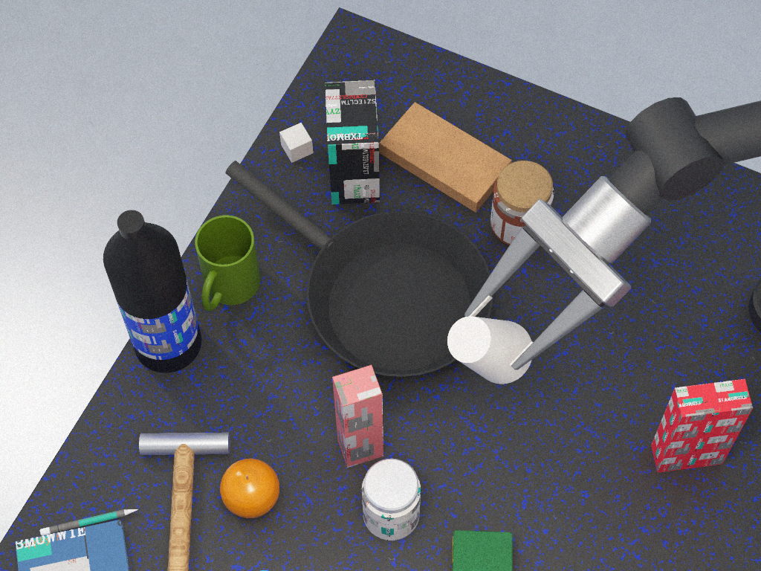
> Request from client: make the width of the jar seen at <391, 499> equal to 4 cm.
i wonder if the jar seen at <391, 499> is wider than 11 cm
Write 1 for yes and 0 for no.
0
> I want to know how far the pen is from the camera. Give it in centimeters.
roughly 182 cm
